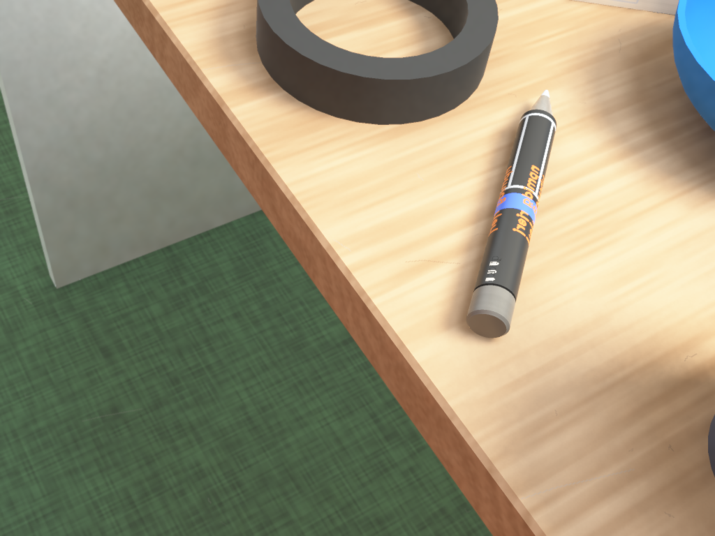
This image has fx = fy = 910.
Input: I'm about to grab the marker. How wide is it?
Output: 0.6 in
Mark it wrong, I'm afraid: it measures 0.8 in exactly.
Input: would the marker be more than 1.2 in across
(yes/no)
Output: no
